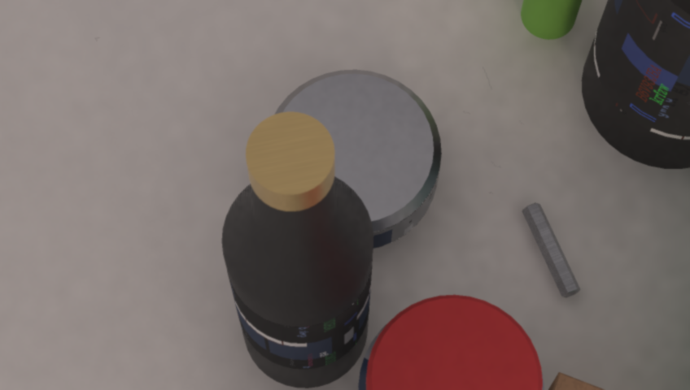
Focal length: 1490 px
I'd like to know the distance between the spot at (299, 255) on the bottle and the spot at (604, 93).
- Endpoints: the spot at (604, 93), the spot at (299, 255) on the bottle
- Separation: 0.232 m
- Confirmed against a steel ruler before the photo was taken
0.232 m
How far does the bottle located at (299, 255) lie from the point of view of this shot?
0.55 m
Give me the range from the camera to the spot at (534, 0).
0.741 m
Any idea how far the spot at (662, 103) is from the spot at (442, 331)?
0.165 m
